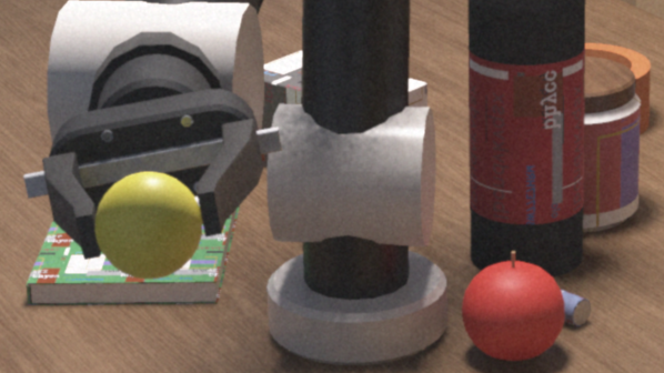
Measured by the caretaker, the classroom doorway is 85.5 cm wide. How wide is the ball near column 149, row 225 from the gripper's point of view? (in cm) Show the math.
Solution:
Depth ~ 81.6 cm
Endpoints: (96, 225), (201, 225)
Span in pixels = 201 - 96 = 105 px
Focal length ~ 2220 px
True span = depth * span in pixels / focal length = 81.6 * 105 / 2220 = 3.9 cm
